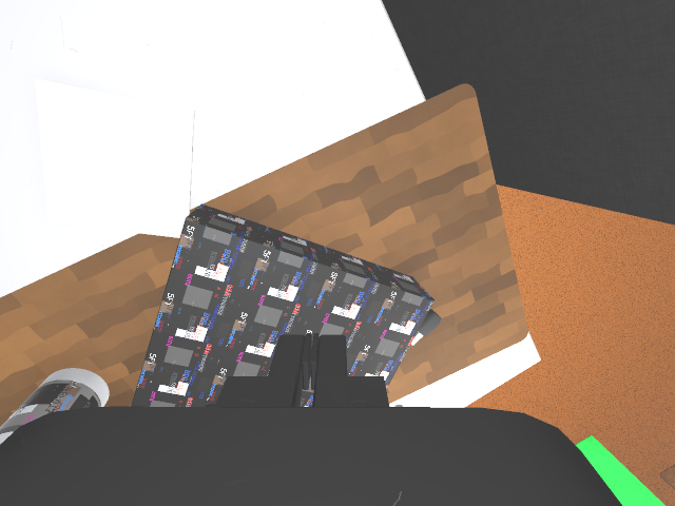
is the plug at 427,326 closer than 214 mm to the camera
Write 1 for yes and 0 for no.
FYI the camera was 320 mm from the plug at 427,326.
0
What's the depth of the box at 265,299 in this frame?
241 mm
